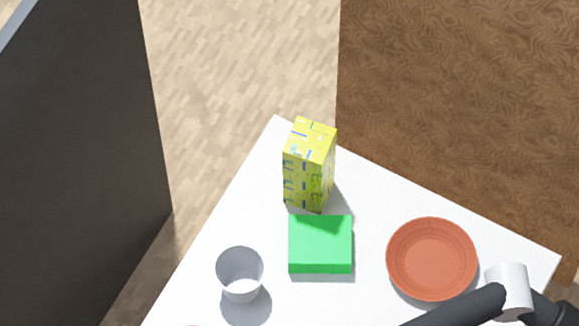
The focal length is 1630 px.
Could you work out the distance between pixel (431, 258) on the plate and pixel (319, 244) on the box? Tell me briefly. 0.19 m
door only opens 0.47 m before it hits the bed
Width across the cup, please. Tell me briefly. Around 0.08 m across.
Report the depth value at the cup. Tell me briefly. Approximately 2.64 m.
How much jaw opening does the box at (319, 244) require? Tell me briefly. Just about 0.1 m.
